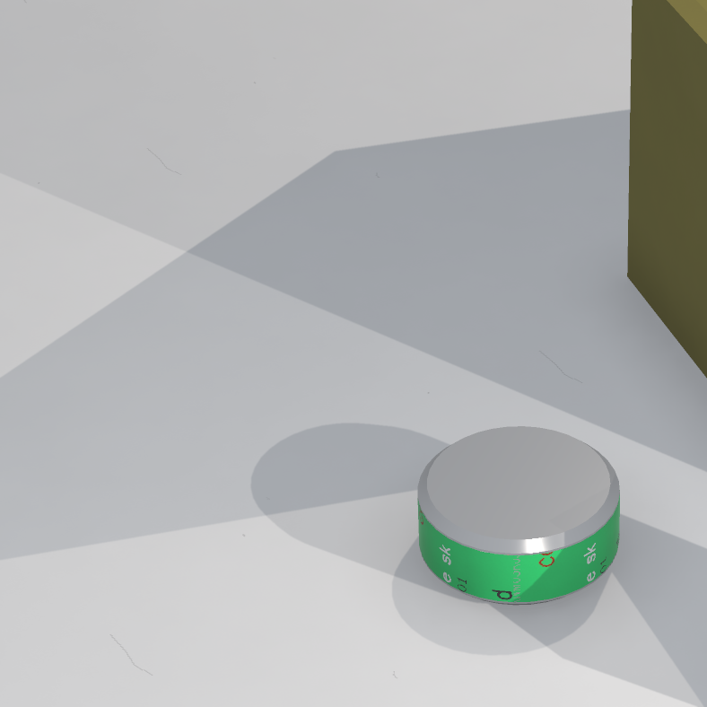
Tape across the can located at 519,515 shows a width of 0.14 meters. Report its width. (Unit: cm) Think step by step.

Real size ≈ 14.0 cm (from the question)
Answer: 14.0 cm
